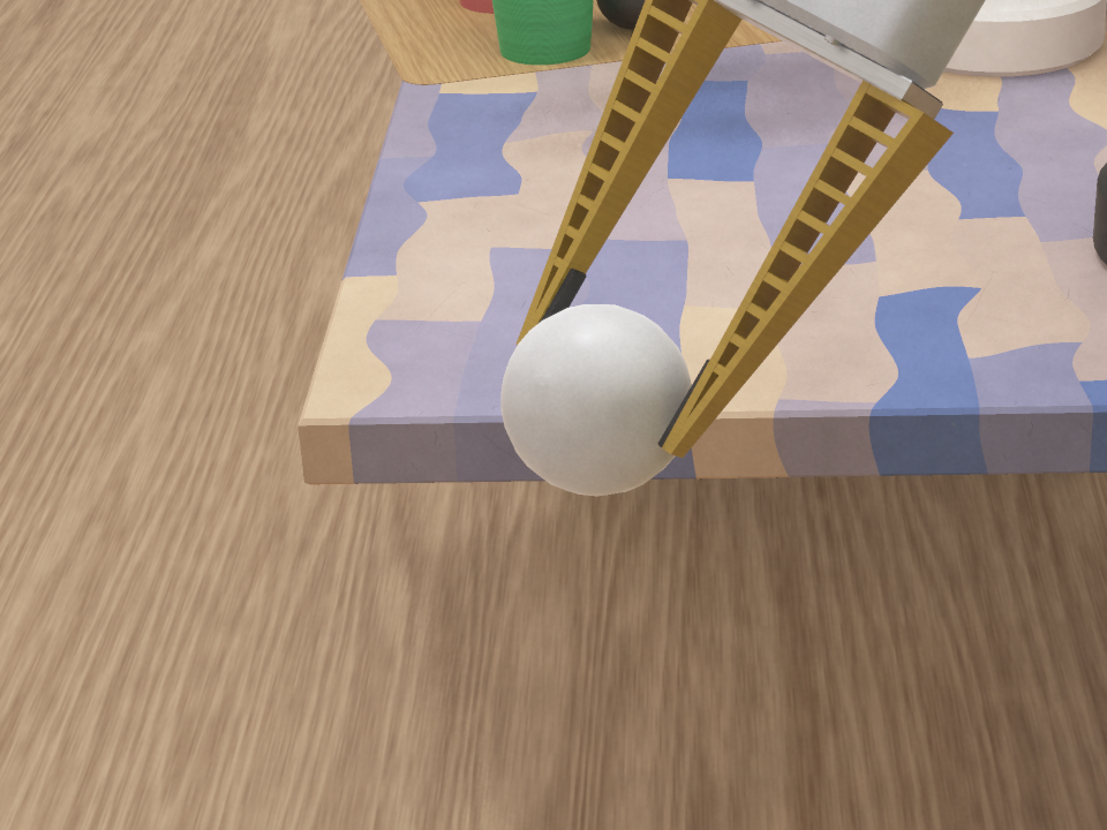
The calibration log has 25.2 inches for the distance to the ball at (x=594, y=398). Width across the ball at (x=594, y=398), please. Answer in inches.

~2 inches

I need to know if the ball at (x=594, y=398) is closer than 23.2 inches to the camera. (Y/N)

N

